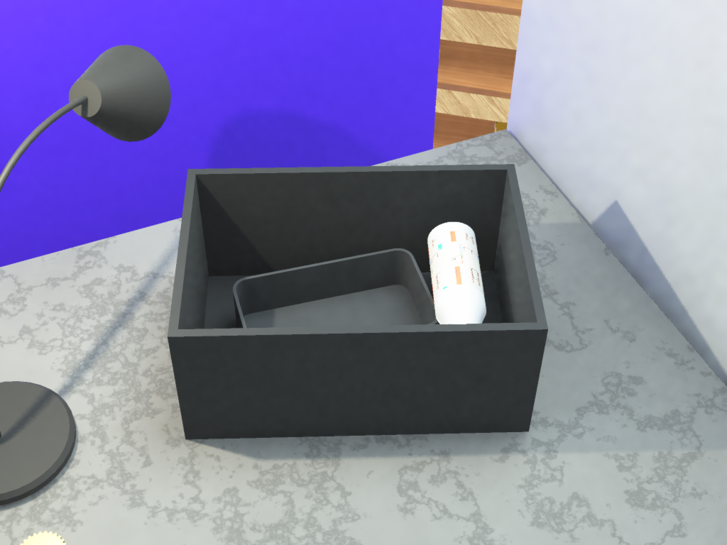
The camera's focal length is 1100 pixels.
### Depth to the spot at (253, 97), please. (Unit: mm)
Roughly 1693 millimetres from the viewpoint.

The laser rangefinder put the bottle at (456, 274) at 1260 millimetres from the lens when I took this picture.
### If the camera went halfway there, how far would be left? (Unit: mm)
That comes to 630 millimetres.

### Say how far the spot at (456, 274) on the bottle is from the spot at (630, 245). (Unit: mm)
It comes to 290 millimetres.

